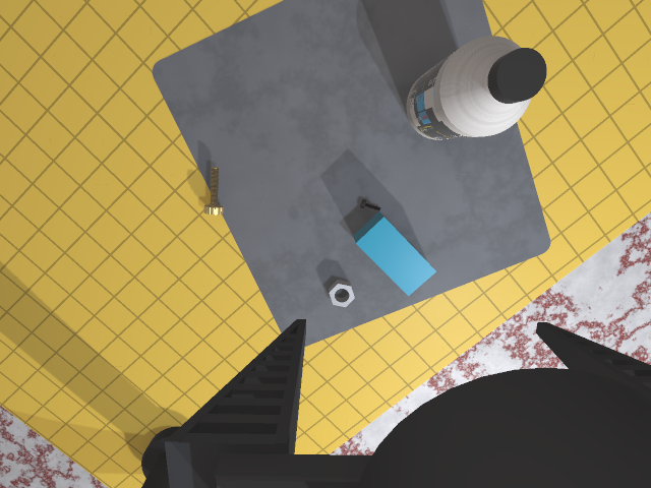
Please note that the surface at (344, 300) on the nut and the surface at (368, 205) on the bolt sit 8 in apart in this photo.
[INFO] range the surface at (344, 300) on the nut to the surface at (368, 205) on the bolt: 8 in
